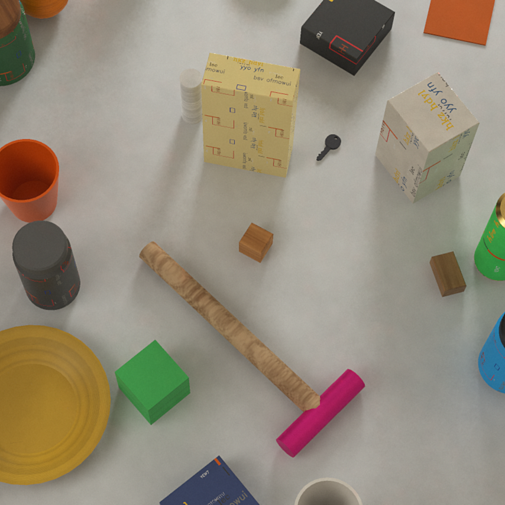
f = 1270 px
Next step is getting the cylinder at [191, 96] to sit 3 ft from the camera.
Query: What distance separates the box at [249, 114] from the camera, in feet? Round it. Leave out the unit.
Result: 4
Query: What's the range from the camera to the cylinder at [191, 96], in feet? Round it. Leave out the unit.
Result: 5
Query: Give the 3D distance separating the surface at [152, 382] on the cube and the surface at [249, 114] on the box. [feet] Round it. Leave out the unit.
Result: 1
